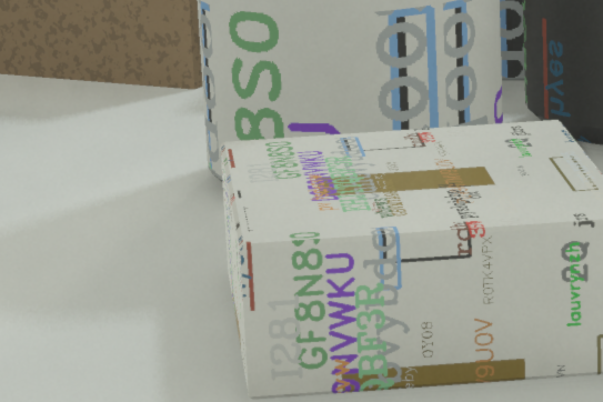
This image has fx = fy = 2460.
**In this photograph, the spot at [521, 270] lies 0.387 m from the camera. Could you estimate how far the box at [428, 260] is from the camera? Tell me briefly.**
That's 0.385 m.

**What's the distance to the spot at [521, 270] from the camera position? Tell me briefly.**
Depth: 0.387 m.

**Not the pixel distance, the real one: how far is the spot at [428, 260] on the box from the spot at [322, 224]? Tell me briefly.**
0.018 m

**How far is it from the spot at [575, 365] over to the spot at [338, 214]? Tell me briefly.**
I get 0.045 m.

